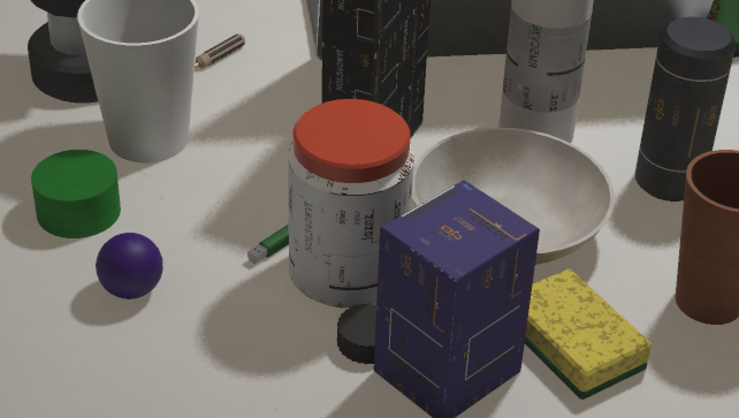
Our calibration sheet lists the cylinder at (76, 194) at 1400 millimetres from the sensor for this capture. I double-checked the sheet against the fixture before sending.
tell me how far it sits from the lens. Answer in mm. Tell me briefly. The answer is 1400 millimetres.
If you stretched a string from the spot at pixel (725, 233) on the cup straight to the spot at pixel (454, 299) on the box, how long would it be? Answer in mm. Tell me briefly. It comes to 282 millimetres.
